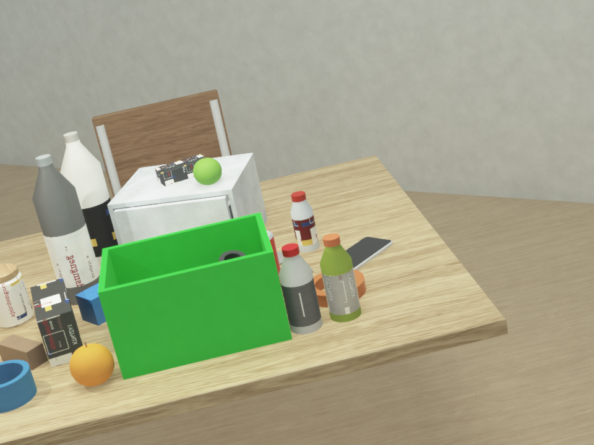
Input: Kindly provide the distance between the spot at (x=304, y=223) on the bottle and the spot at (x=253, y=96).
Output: 2.8 metres
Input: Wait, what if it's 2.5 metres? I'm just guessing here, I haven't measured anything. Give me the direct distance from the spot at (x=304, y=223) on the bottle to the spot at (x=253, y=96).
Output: 2.8 metres
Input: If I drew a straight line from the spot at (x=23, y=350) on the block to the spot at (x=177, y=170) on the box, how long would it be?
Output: 0.53 metres
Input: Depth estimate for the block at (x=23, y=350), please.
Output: 1.81 metres
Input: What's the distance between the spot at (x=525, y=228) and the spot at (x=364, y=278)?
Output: 2.15 metres
